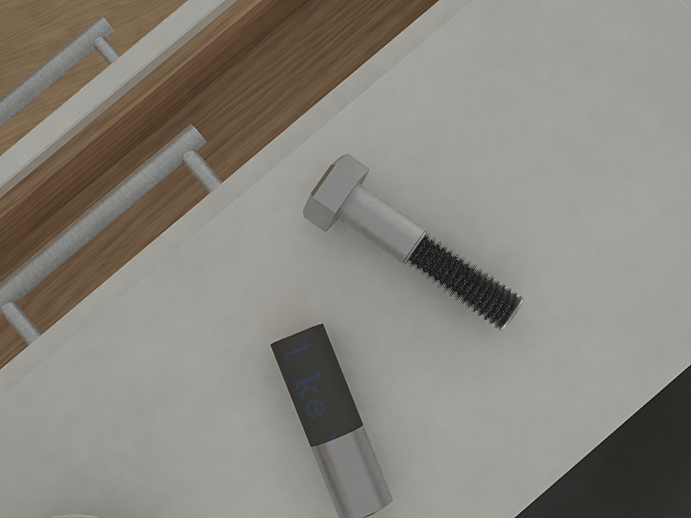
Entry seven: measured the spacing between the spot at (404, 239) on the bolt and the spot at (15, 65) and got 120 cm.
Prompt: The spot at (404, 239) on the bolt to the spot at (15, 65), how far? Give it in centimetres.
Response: 120 cm

